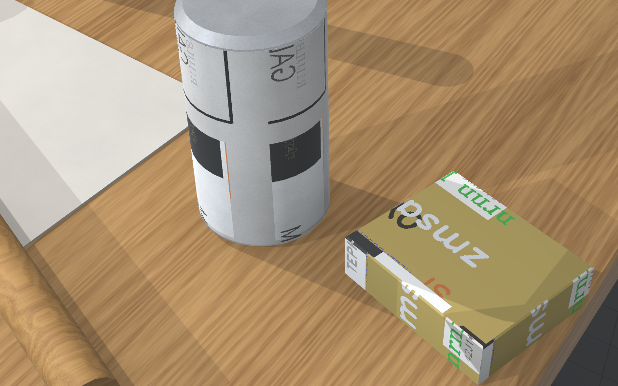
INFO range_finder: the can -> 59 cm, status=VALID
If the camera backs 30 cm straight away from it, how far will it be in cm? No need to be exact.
89 cm.
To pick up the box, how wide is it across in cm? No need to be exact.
Approximately 12 cm.
